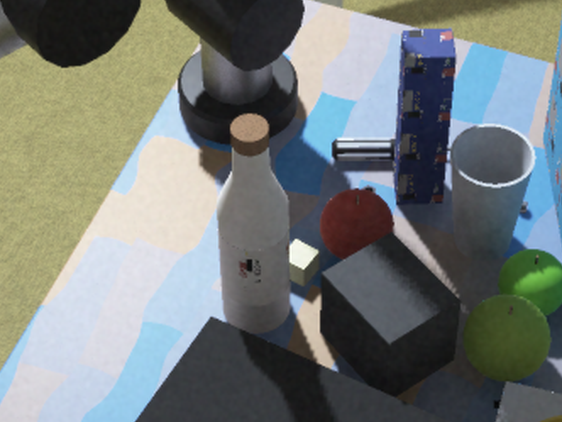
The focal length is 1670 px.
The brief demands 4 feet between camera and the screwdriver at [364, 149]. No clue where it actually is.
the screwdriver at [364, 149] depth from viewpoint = 5 feet
